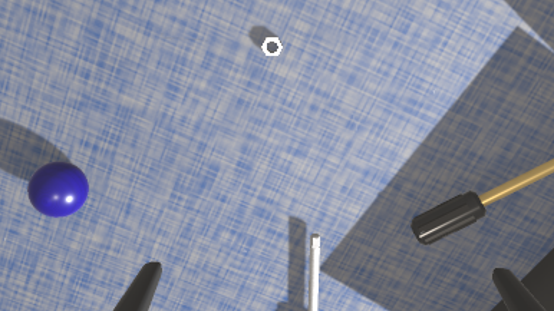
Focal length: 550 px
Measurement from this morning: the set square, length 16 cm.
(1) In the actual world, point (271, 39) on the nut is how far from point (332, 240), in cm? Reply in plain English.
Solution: 17.2 cm or so.
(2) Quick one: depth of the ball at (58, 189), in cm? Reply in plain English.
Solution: Depth: 40.4 cm.
